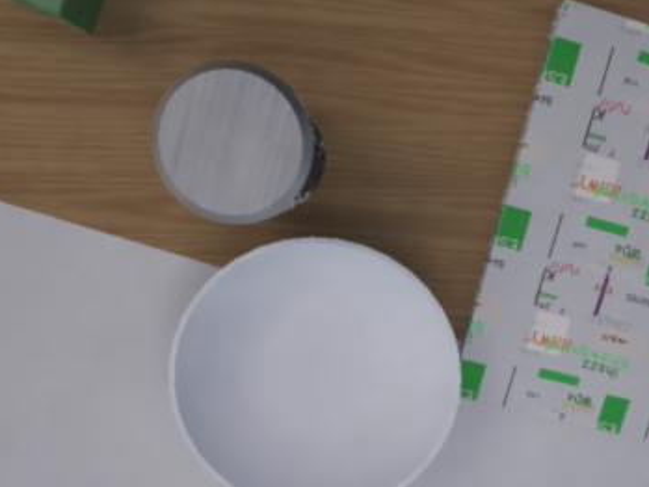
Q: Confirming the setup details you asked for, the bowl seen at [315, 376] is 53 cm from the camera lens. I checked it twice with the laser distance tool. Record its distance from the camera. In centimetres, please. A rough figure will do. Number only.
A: 53
